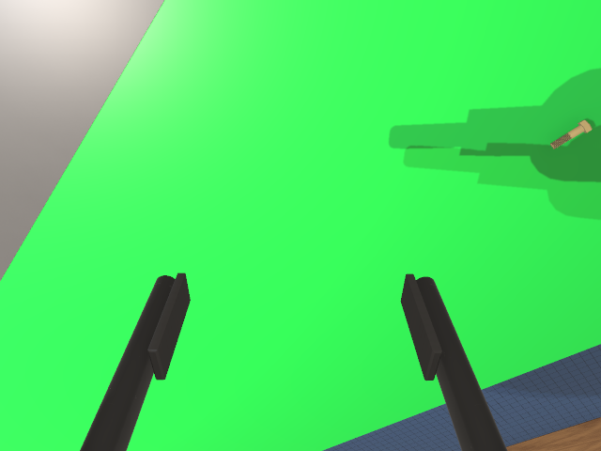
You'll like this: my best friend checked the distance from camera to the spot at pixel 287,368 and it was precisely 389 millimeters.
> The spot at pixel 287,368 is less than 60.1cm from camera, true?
Yep.
